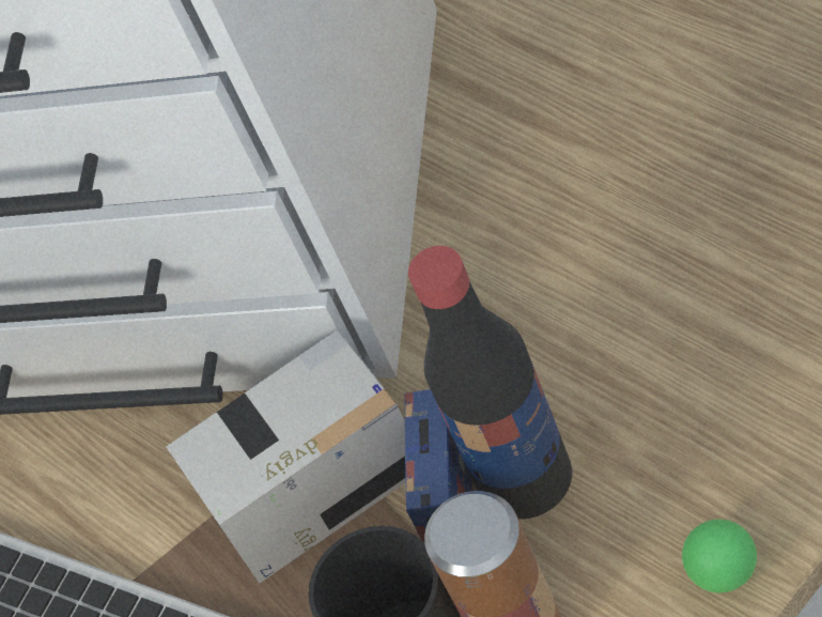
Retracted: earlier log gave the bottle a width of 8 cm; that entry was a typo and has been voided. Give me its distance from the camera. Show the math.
Physical span ≈ 5.9 cm
Opposite edges: (435, 400), (532, 362)
Span in pixels = √((532 - 435)² + (400 - 362)²) = 104 px
Focal length ≈ 2230 px
Distance = focal length · physical span / span in pixels = 2230 · 5.9 / 104 = 126.5 cm
